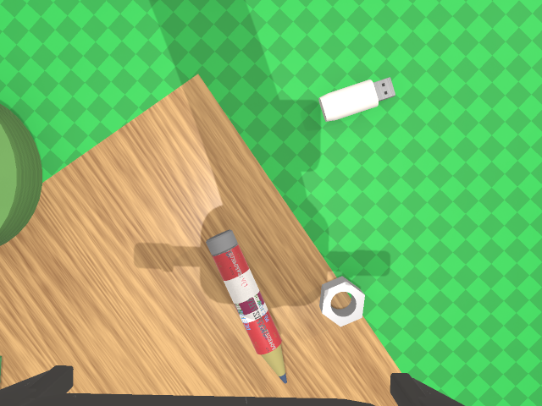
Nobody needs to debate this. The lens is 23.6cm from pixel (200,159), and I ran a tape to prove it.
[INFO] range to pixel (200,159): 23.6cm
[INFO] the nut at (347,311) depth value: 23.4cm
